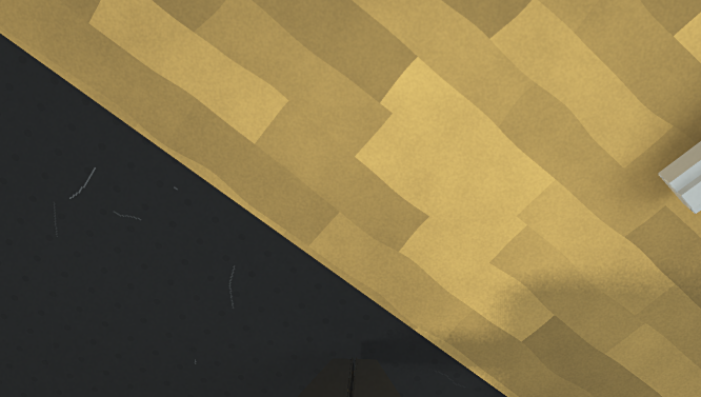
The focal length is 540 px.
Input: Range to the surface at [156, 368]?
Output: 18.3 cm
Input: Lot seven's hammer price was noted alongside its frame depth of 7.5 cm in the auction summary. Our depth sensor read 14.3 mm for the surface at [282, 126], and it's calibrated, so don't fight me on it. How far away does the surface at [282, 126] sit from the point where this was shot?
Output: That 14.3 mm doesn't fit this picture. I'd estimate 14.3 cm.
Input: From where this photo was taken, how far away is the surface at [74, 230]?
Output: 16.4 cm
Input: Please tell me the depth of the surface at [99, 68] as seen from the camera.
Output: 14.1 cm
